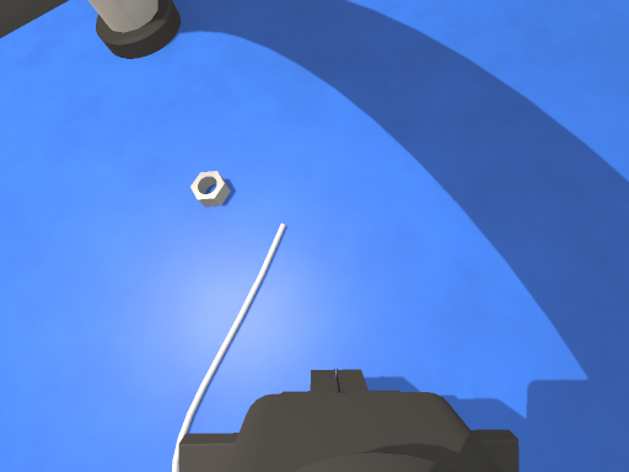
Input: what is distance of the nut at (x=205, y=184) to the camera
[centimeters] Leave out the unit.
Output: 26.4
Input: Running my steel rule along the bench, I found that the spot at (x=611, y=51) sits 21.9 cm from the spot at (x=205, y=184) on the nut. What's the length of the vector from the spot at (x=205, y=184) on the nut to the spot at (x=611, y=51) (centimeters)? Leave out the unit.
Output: 21.9
